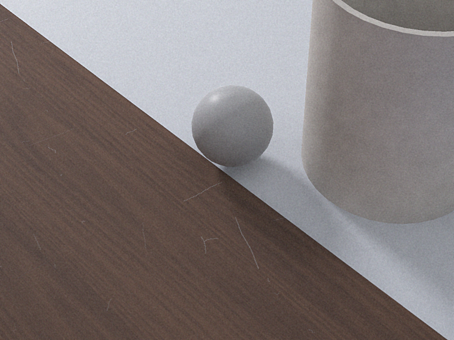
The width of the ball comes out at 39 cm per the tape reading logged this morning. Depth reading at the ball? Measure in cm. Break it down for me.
39 cm can't be right, so I'll go by the picture.
Real size: about 3.9 cm
Endpoints: (203, 154), (261, 97)
Apparent size = sqrt((261 - 203)^2 + (154 - 97)^2) = 81 px
Focal length: about 780 px
Depth = focal length * real size / apparent size = 780 * 3.9 / 81 = 37.6 cm
